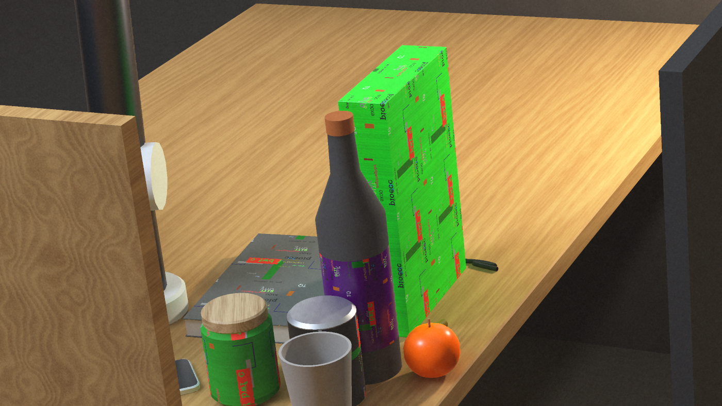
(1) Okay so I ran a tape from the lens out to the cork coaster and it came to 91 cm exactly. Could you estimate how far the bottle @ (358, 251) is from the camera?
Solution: Approximately 197 cm.
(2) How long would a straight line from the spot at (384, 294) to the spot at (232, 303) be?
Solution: 16 cm
